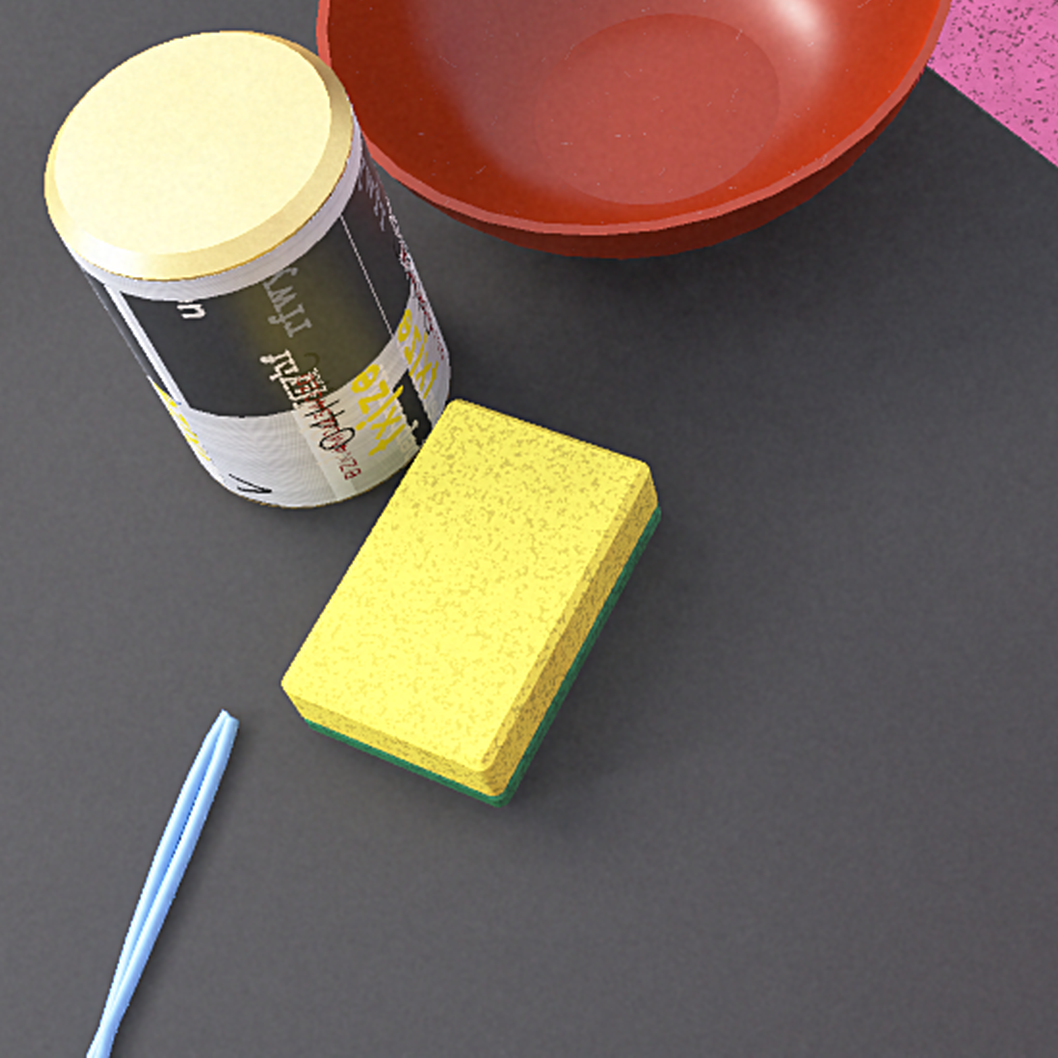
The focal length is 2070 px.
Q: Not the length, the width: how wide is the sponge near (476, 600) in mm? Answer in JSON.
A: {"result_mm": 62}
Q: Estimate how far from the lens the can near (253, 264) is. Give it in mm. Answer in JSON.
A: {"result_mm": 463}
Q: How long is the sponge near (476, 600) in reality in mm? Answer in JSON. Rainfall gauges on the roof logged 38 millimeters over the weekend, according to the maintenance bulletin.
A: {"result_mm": 91}
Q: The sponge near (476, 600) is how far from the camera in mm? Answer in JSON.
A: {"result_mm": 501}
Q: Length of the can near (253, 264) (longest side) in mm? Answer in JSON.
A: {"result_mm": 125}
